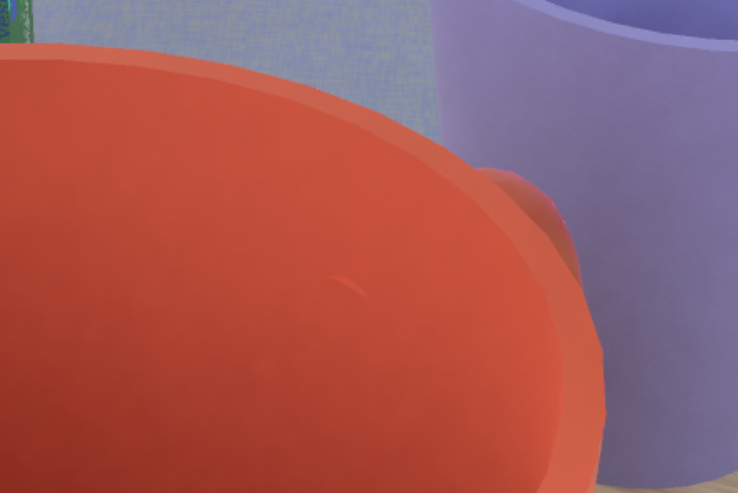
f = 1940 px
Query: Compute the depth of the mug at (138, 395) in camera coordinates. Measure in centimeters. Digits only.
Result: 19.3
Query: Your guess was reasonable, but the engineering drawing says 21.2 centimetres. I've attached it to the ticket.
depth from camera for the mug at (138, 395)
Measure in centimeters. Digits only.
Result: 21.2
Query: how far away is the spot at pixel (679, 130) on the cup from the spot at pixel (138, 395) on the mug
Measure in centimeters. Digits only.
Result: 9.2
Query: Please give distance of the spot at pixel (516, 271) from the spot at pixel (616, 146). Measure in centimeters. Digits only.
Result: 10.7
